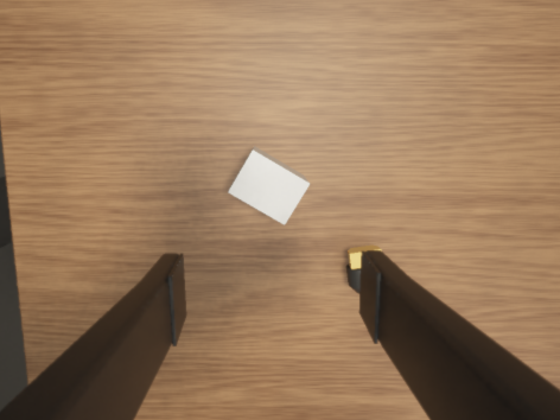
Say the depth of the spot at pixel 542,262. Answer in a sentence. The z-distance from the camera to the spot at pixel 542,262 is 306 millimeters.
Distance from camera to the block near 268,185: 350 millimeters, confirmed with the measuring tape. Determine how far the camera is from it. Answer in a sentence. The camera depth at the block near 268,185 is 350 millimeters.
